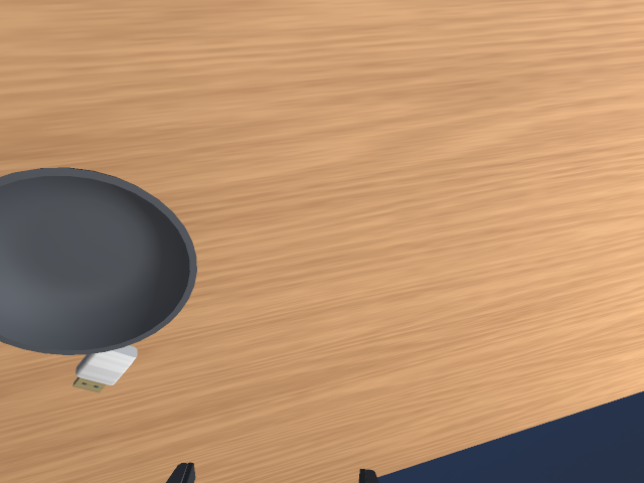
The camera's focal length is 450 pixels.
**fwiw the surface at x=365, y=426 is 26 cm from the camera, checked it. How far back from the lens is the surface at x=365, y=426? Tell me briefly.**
The surface at x=365, y=426 has a depth from the camera of 26 cm.

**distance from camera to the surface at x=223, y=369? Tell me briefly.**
The surface at x=223, y=369 has a depth from the camera of 19.7 cm.

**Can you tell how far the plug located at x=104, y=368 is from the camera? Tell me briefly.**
The camera sees the plug located at x=104, y=368 at a depth of 16.9 cm.

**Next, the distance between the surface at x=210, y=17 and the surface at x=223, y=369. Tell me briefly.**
The Euclidean distance from the surface at x=210, y=17 to the surface at x=223, y=369 measures 14 cm.

